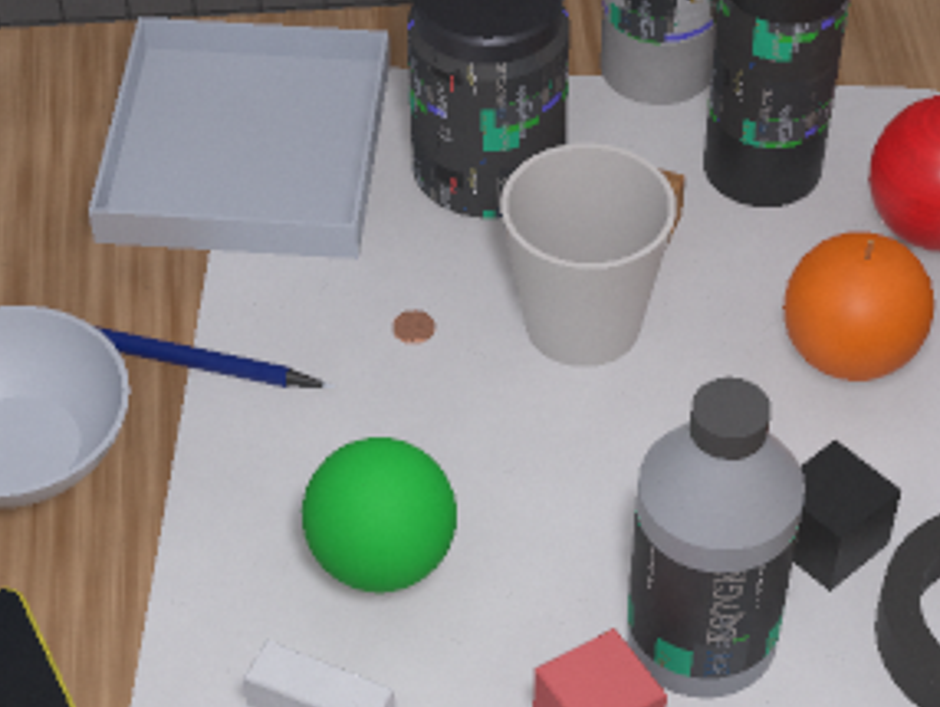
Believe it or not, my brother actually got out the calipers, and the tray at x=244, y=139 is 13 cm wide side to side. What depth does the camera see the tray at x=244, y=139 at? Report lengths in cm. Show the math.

True span ~ 13.0 cm (from the question)
Edge pixels: (111, 129), (377, 145)
Span in pixels = sqrt((377 - 111)**2 + (145 - 129)**2) = 266 px
Focal length ~ 2280 px
Depth = focal length * true span / span in pixels = 2280 * 13.0 / 266 = 111.4 cm
